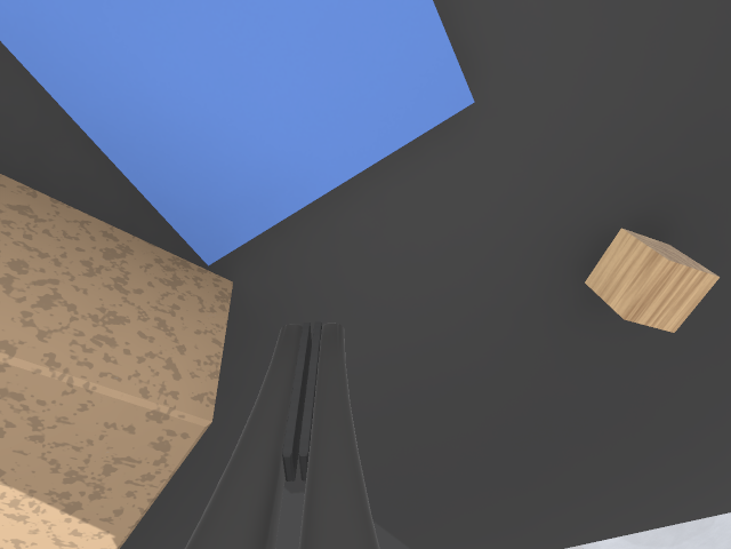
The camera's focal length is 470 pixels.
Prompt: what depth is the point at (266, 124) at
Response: About 96 mm.

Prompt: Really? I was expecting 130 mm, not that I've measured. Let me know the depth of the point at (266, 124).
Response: I'd say 96 mm.

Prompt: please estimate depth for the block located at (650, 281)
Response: Approximately 120 mm.

